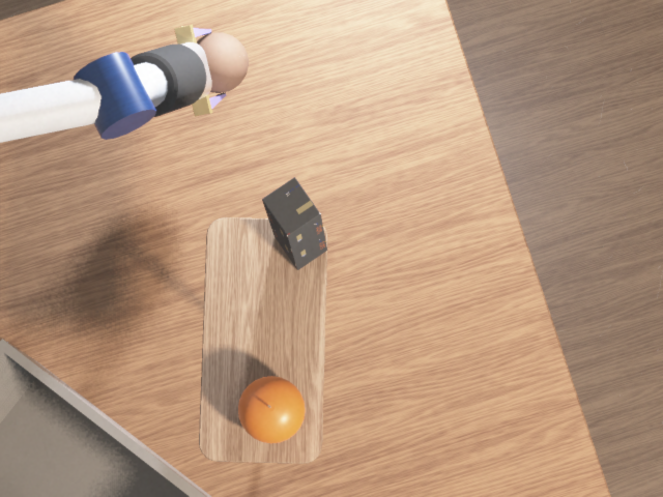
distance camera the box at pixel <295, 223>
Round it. 1.9m
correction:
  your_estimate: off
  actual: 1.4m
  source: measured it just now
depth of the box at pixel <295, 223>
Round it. 1.4m
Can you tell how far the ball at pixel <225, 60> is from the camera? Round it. 1.6m
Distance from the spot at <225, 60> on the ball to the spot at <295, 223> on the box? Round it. 0.3m
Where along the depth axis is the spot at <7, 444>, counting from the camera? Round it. 1.7m
